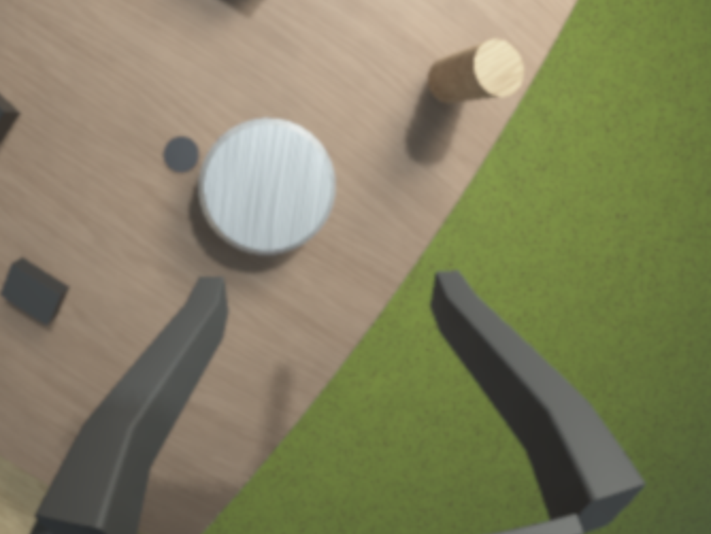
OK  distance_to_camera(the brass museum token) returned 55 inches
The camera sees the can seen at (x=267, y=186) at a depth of 11 inches.
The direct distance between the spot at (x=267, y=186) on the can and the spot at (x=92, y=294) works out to 6 inches.
